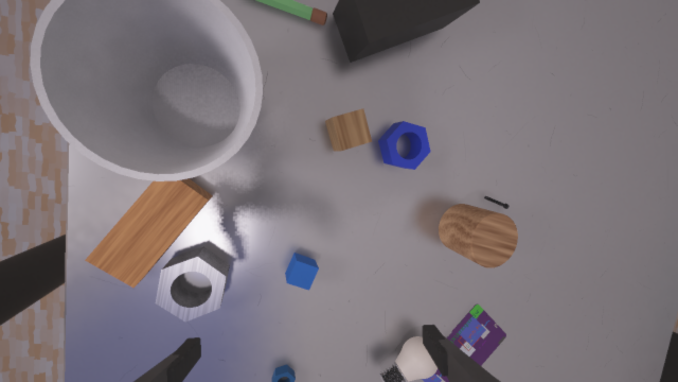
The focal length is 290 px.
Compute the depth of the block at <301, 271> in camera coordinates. 205 mm
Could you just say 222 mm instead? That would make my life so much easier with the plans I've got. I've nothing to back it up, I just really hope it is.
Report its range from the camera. 205 mm
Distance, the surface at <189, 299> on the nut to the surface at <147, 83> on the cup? 140 mm
